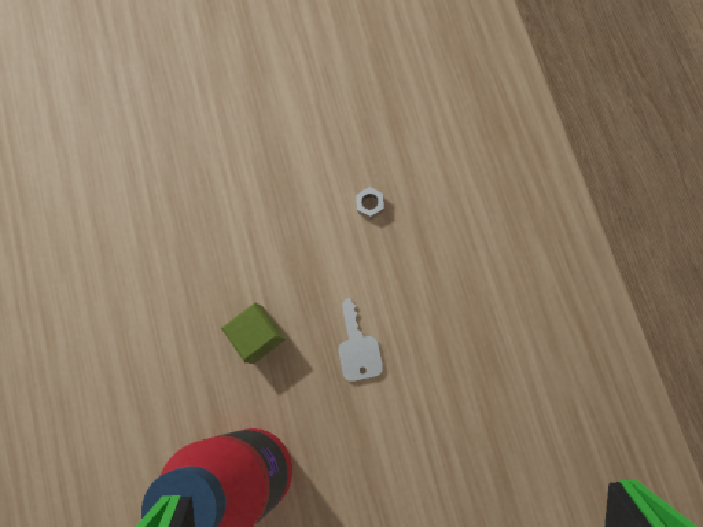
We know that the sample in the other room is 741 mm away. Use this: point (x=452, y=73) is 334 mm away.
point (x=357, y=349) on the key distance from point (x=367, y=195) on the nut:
78 mm
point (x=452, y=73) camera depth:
334 mm
